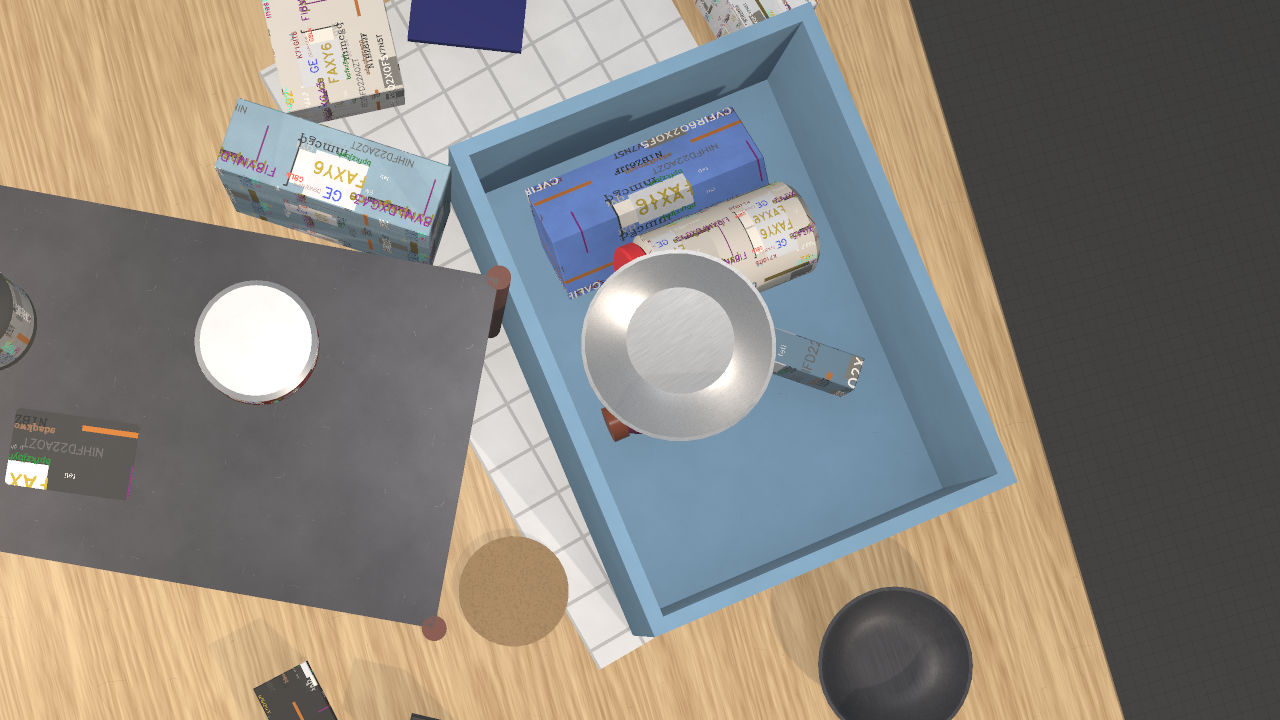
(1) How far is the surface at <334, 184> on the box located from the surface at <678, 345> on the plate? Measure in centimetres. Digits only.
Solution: 30
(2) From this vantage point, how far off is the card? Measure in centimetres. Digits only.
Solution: 181
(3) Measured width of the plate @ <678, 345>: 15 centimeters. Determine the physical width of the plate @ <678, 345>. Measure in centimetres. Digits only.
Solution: 15
